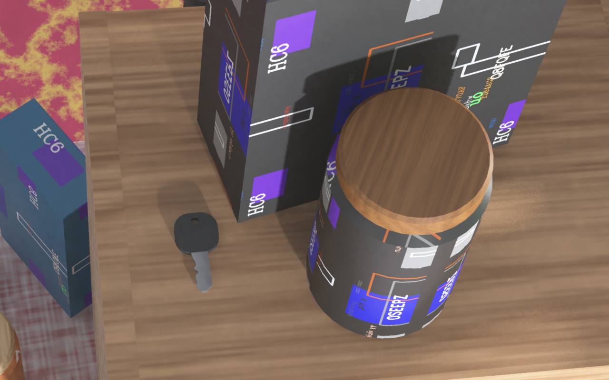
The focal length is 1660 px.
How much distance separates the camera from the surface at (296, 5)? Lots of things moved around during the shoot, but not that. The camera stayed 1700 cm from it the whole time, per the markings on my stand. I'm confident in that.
That 1700 cm doesn't fit this picture. I'd estimate 69.1 cm.
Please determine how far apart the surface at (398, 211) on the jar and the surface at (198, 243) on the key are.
approximately 15.8 cm
